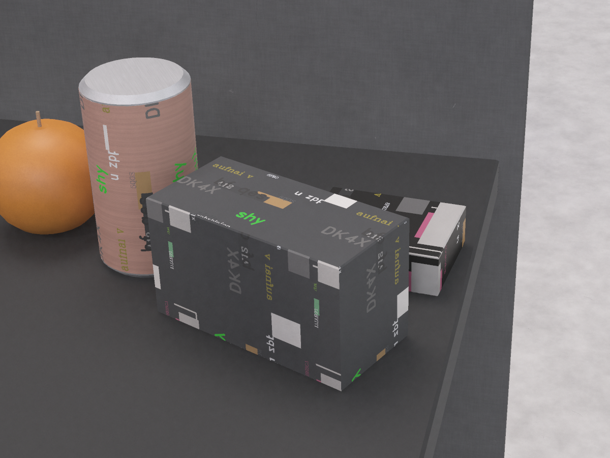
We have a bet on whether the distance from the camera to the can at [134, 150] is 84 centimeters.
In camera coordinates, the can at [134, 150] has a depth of 71 centimeters.
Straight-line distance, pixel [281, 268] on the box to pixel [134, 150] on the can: 13 centimeters.
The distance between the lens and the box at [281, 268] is 64 centimeters.
